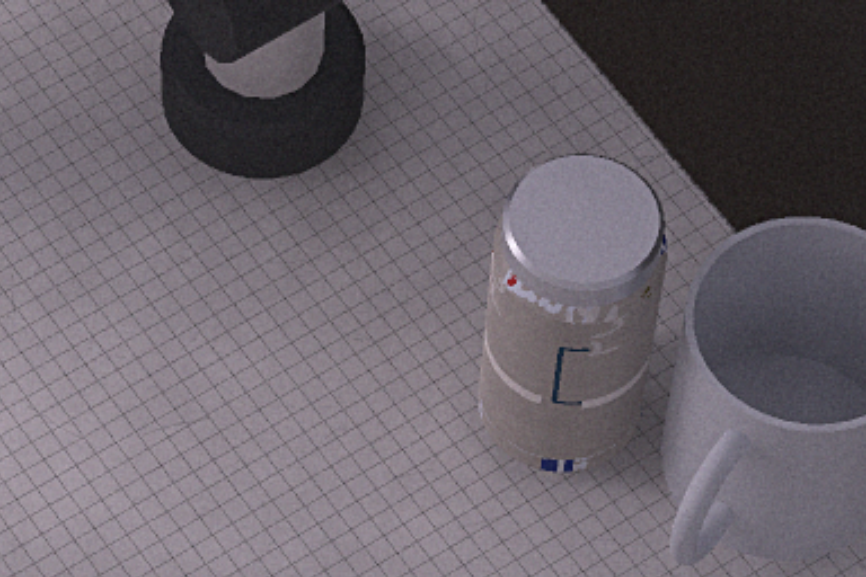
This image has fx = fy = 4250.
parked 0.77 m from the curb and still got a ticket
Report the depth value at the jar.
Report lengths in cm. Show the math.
Real span: about 6.0 cm
Edge pixels: (488, 299), (655, 326)
Apparent span = sqrt((655 - 488)^2 + (326 - 299)^2) = 169 px
Depth = focal length * real span / apparent span = 4250 * 6.0 / 169 = 150.9 cm
